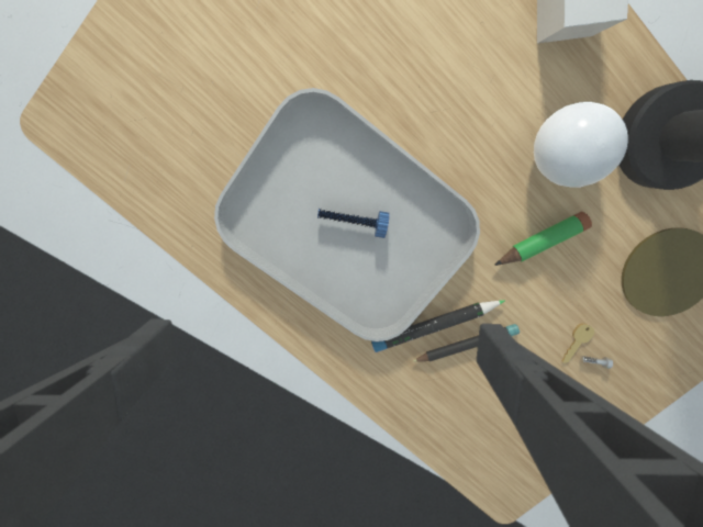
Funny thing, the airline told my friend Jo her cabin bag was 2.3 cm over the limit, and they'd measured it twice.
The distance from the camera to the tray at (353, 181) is 36.4 cm.
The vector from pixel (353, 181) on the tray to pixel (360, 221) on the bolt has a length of 3.8 cm.
